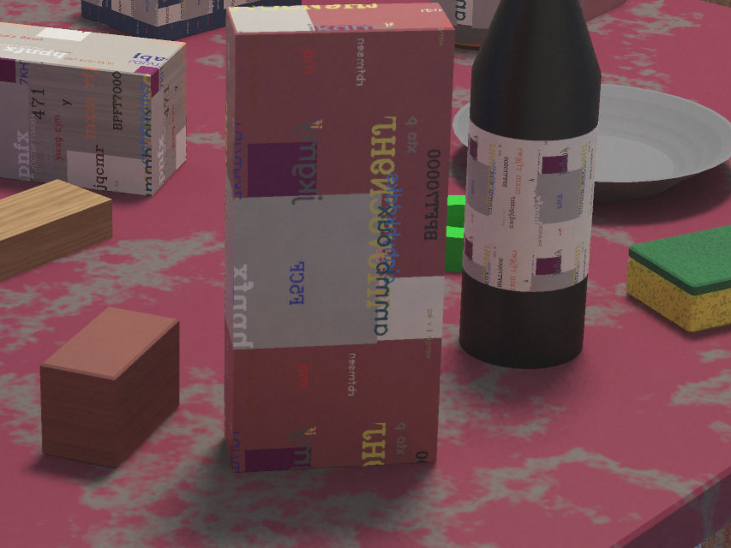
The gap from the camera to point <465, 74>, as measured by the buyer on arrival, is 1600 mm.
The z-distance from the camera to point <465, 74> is 1600 mm.
